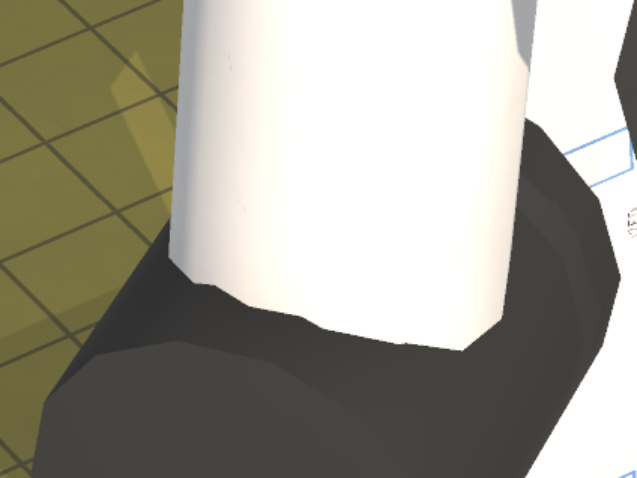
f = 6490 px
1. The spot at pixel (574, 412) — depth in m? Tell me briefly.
About 1.75 meters from the camera.
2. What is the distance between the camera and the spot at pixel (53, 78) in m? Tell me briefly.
Around 1.96 meters.
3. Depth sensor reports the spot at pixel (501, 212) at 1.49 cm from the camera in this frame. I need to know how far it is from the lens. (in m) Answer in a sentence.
I think there's been a mix-up: it looks like 1.49 meters, not 1.49 cm.
